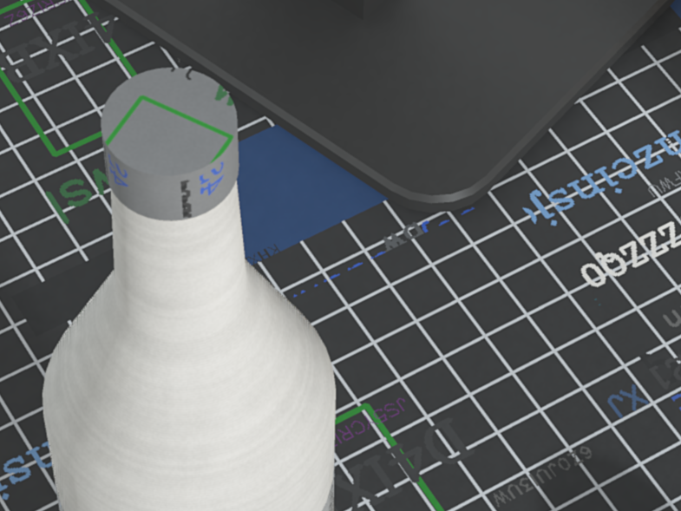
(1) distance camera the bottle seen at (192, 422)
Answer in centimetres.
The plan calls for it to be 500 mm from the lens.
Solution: About 59.7 cm.
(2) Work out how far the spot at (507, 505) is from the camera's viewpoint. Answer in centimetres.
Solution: About 82.8 cm.
